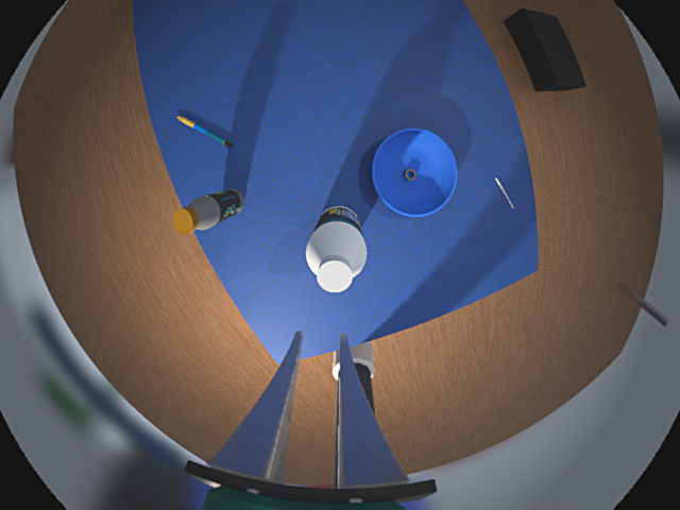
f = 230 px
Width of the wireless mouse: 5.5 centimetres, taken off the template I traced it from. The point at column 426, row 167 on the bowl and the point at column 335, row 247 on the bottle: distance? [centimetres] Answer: Straight-line distance, the point at column 426, row 167 on the bowl to the point at column 335, row 247 on the bottle: 20.8 centimetres.
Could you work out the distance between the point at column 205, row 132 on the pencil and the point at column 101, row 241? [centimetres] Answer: The direct distance between the point at column 205, row 132 on the pencil and the point at column 101, row 241 works out to 185.6 centimetres.
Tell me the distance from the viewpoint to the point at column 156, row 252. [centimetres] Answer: Along the camera's viewing axis, the point at column 156, row 252 is 115 centimetres out.
